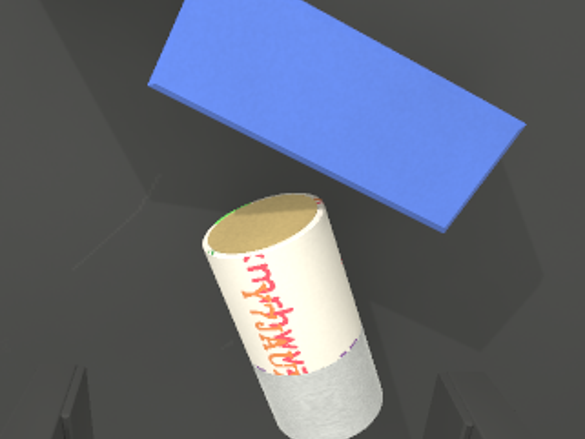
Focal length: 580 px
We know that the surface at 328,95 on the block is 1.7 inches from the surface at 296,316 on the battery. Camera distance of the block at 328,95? It's 4 inches away.
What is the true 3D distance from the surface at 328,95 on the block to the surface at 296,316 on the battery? No need to estimate: it's 1.7 inches.
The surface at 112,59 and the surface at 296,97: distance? I get 1.7 inches.
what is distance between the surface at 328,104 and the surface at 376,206 Straight line: 1.6 inches.
